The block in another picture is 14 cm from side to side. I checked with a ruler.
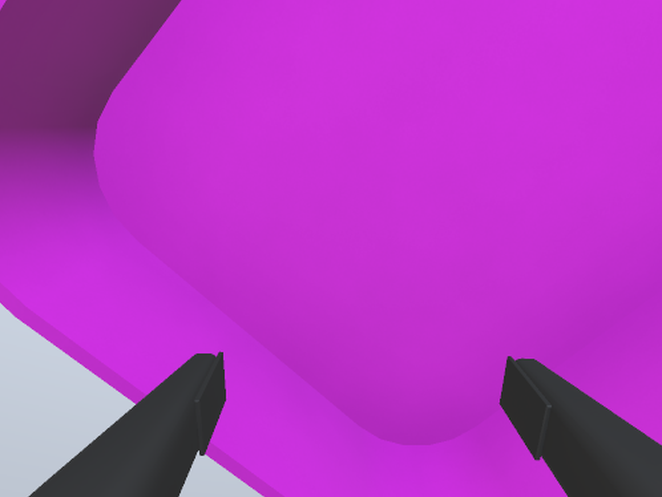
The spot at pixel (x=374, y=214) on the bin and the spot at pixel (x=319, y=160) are 3 cm apart.
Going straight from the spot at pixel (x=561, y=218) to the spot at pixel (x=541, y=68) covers 5 cm.
